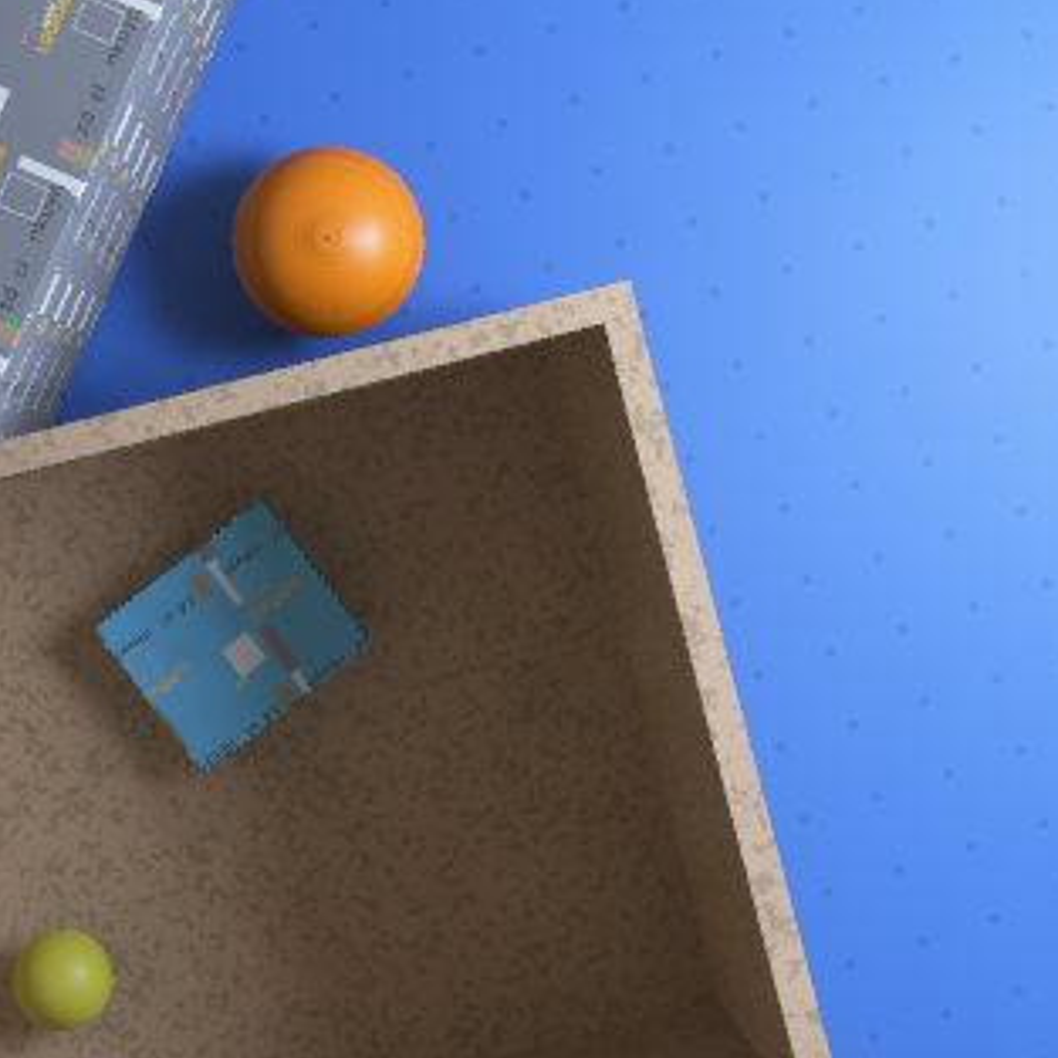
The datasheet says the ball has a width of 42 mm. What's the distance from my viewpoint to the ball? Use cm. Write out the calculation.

Real size = 4.2 cm (your figure)
Endpoints: (15, 980), (109, 980)
Apparent size = 109 - 15 = 94 px
Focal length ≈ 3020 px
Distance = focal length · real size / apparent size = 3020 · 4.2 / 94 = 134.9 cm
